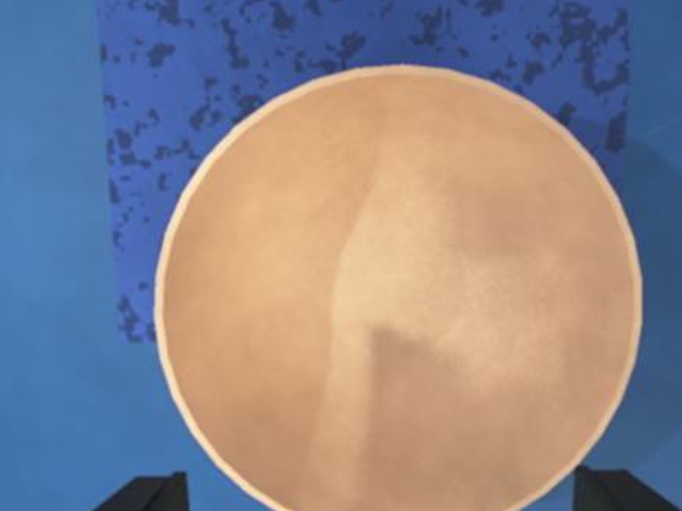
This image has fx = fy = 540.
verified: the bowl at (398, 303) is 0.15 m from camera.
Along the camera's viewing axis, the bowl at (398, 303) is 0.15 m out.
